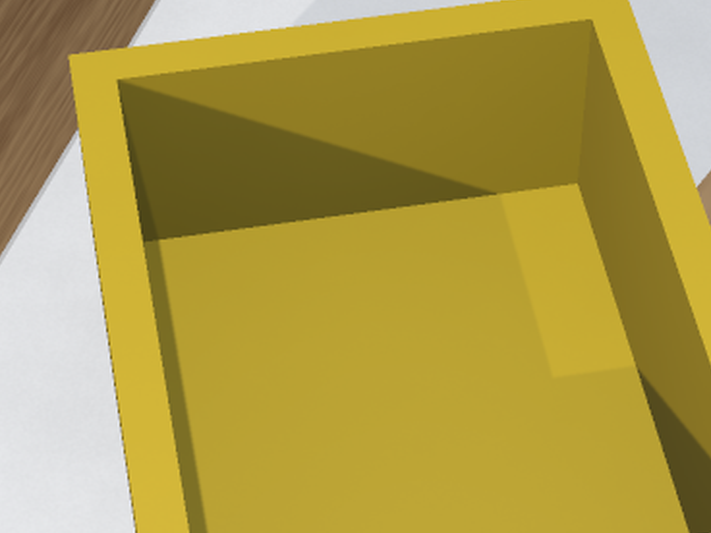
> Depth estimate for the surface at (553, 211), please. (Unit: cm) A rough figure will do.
Looks like 48 cm.
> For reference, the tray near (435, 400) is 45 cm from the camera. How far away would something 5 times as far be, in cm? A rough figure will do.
It works out to 225 cm.
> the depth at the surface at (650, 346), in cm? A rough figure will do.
44 cm.
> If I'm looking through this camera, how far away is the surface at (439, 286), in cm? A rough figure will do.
47 cm.
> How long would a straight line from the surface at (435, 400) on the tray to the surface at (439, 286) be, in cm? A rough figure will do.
It comes to 3 cm.
